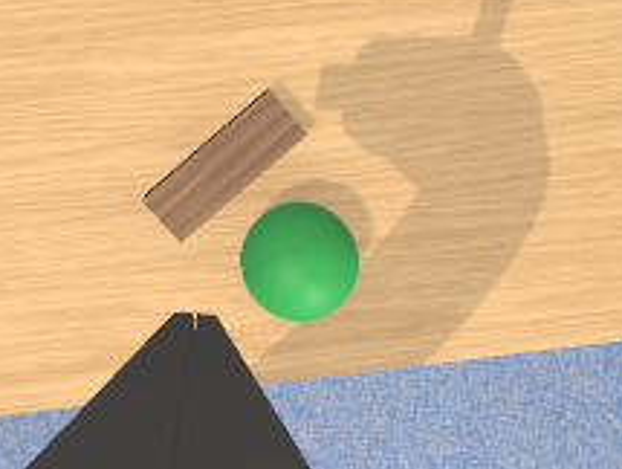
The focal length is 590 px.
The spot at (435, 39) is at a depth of 14.6 inches.
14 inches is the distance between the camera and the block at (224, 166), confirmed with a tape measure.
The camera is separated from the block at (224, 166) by 14 inches.
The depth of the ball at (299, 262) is 13 inches.
